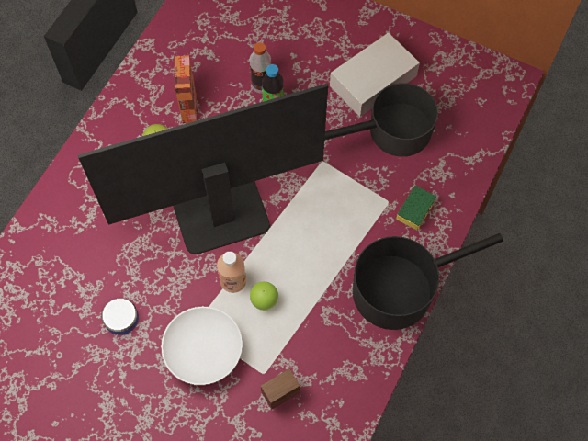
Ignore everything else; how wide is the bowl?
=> 0.18 meters.
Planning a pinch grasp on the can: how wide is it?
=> 0.08 meters.
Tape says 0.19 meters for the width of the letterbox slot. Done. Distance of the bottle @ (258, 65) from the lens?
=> 2.34 meters.
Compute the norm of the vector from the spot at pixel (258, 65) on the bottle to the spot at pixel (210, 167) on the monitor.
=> 0.42 meters.
